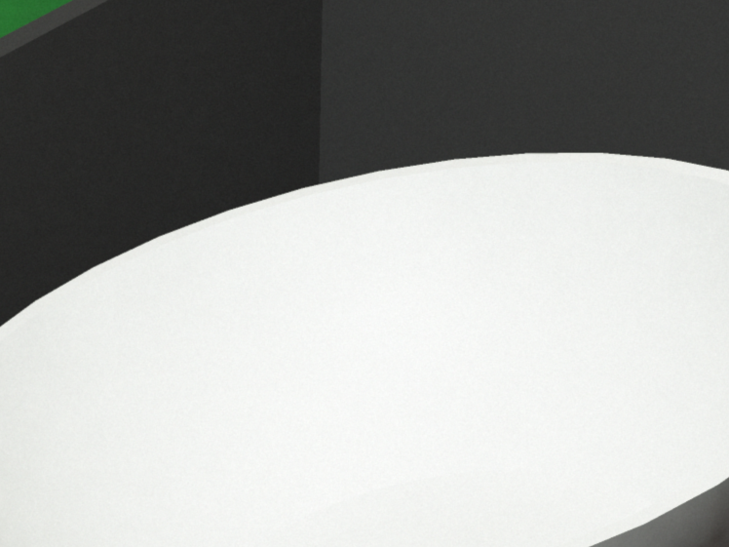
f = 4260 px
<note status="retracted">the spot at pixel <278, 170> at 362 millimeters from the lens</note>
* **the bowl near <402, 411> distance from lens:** 611 millimeters
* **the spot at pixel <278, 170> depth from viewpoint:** 730 millimeters
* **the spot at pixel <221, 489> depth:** 602 millimeters
